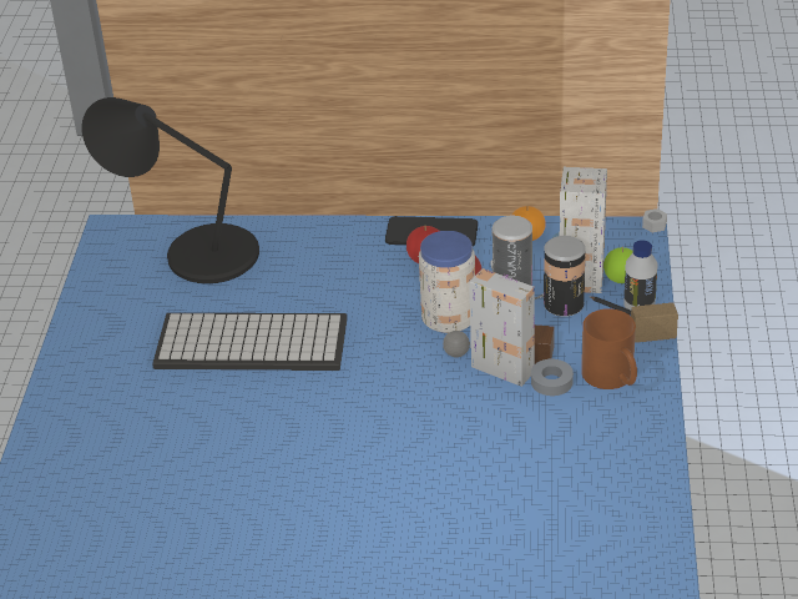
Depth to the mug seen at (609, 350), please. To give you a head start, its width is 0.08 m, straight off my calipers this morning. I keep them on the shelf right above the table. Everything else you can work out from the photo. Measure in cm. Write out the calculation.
Physical size ~ 8.0 cm (as stated)
Edge pixels: (582, 348), (634, 348)
Size in the image = 634 - 582 = 52 px
Focal length ~ 1680 px
Depth = focal length * physical size / size in the image = 1680 * 8.0 / 52 = 258.5 cm
